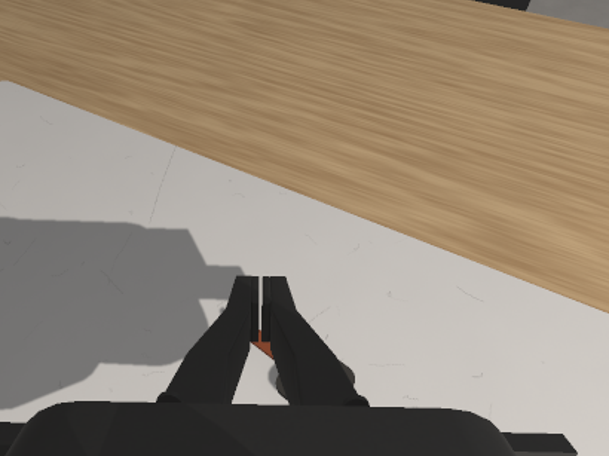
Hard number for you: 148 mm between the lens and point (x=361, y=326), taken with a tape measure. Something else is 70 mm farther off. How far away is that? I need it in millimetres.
Going by the figure you gave, it's 218 mm.
